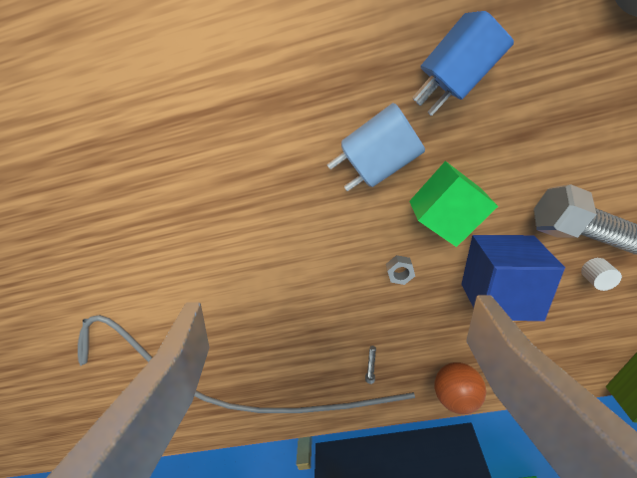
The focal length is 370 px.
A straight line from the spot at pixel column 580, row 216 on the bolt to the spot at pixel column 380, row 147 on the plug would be 13.6 cm long.
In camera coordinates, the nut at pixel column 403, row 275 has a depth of 29.5 cm.
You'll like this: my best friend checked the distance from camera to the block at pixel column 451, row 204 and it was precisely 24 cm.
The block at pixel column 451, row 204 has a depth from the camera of 24 cm.
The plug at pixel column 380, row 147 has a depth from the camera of 22.9 cm.
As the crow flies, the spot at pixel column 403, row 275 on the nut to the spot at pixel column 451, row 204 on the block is 8 cm.
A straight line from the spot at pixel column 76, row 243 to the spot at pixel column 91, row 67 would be 13.8 cm long.
